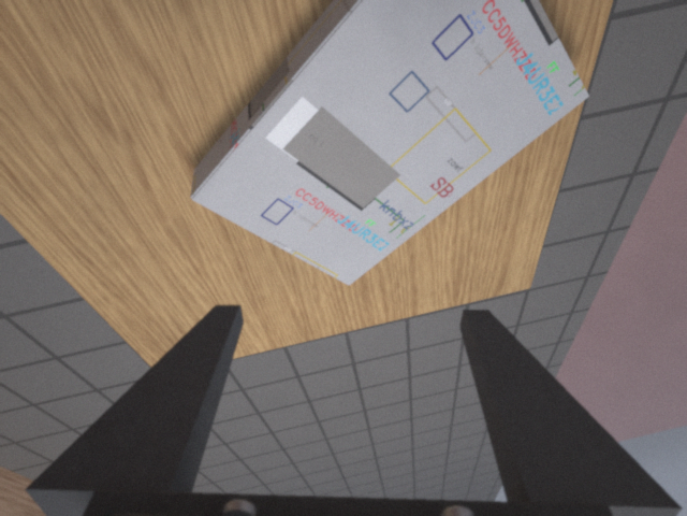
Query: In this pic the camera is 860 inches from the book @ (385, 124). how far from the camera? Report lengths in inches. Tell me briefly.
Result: That 860 inches doesn't fit this picture. I'd estimate 7.9 inches.
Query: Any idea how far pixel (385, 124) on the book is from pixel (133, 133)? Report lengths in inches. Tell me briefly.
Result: Straight line: 5 inches.
